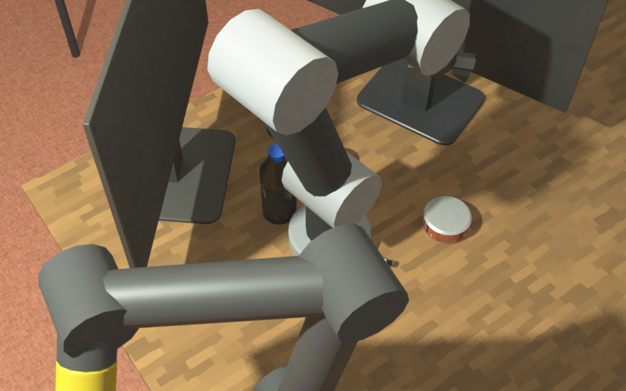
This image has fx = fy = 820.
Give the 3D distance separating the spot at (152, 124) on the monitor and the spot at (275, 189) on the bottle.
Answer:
They're about 0.25 m apart.
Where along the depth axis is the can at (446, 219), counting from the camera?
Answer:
The depth is 1.43 m.
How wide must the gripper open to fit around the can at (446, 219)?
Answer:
I'd say 0.08 m.
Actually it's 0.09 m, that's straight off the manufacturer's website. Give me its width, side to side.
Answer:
0.09 m wide.
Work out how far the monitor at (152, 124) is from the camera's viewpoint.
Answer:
1.35 m.
